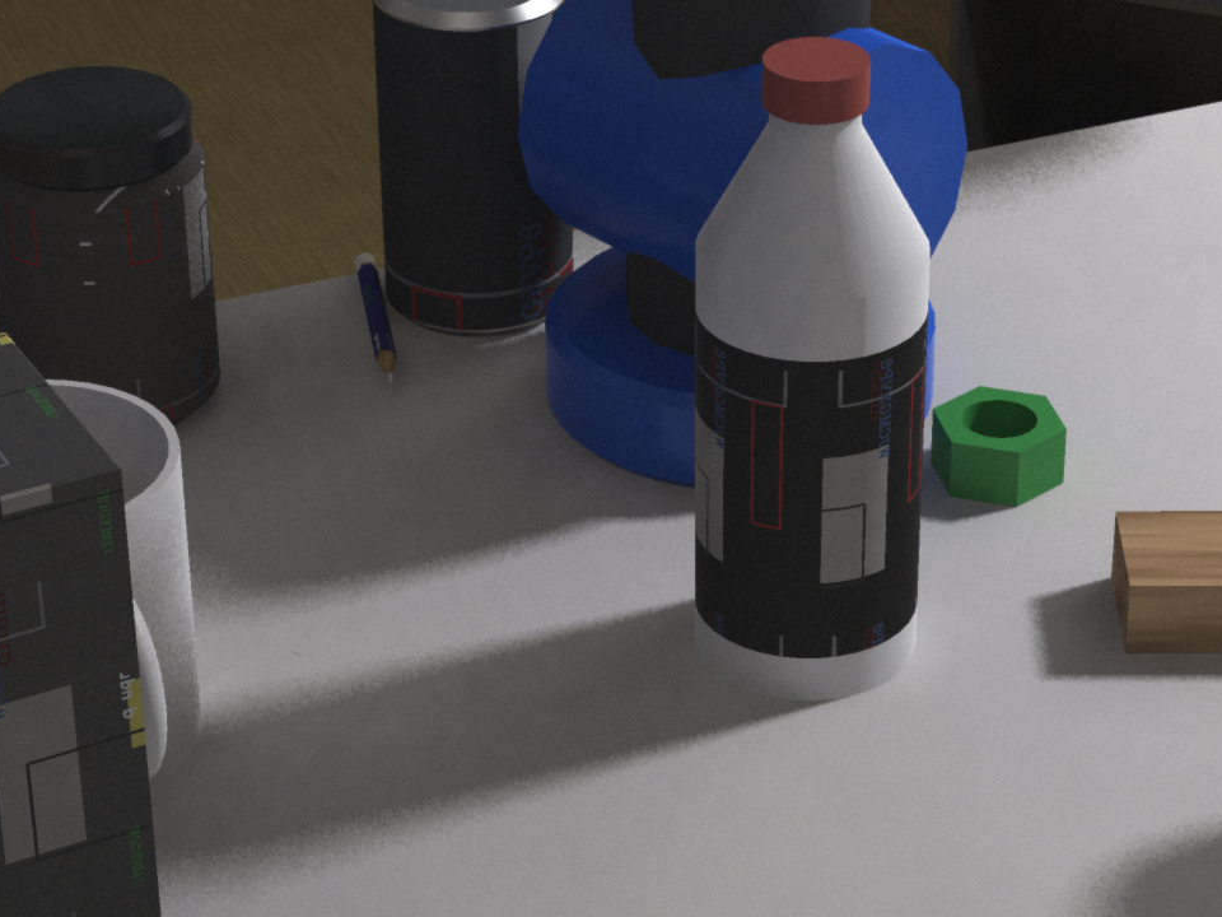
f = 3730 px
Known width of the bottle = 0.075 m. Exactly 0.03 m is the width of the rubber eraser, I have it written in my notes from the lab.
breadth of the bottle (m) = 0.075
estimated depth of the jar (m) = 1.357
